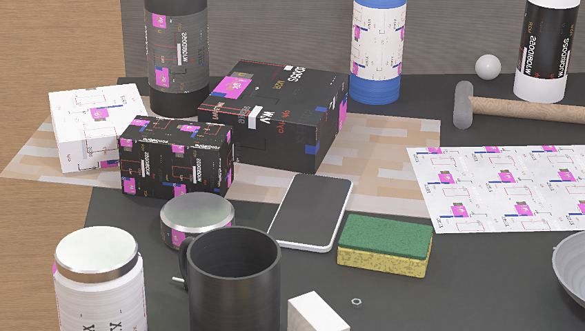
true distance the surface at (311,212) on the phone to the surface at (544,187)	31 cm
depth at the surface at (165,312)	99 cm
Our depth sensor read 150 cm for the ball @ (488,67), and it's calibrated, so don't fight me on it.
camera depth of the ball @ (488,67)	150 cm
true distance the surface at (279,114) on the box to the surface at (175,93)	20 cm
